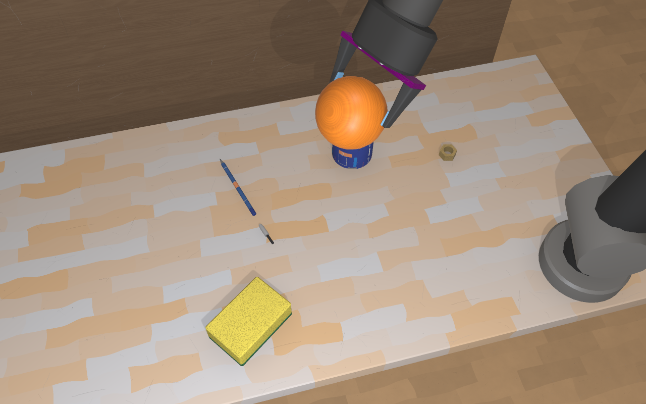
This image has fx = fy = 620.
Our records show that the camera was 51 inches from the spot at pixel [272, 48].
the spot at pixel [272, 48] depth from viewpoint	51 inches.
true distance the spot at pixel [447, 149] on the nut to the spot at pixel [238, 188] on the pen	15 inches.
